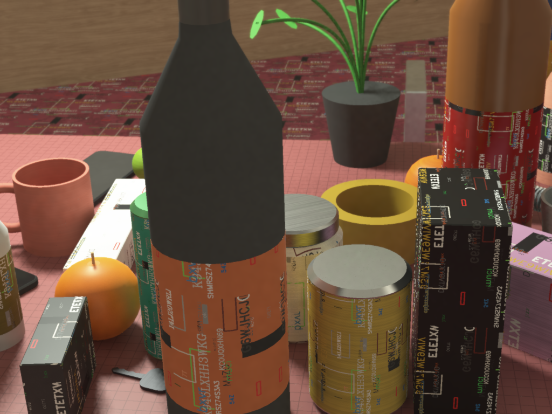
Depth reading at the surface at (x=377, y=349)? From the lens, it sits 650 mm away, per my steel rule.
650 mm.
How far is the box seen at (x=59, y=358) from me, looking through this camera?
Approx. 649 mm.
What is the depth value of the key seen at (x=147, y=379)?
Approx. 732 mm.
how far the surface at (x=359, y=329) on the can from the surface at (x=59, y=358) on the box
Approx. 216 mm.
